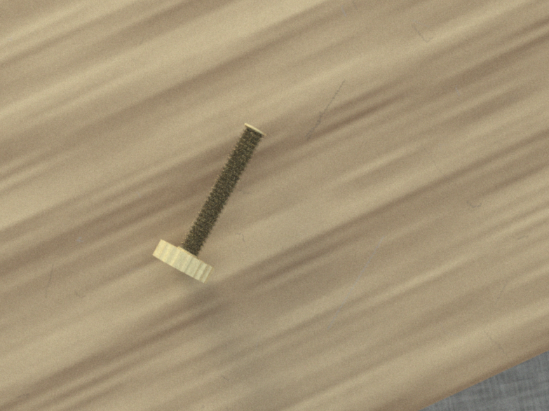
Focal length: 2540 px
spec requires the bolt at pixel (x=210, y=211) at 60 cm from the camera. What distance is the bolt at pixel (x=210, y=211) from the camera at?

about 50 cm

